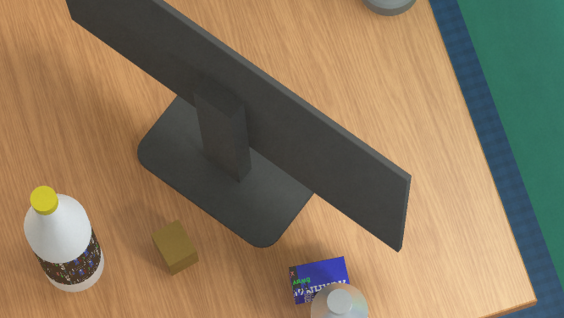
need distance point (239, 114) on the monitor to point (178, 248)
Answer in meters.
Somewhere around 0.25 m.
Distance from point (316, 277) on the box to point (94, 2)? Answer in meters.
roughly 0.44 m
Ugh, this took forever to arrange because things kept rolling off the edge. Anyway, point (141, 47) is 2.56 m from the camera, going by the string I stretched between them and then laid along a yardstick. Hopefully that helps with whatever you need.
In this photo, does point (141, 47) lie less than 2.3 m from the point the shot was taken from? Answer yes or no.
No
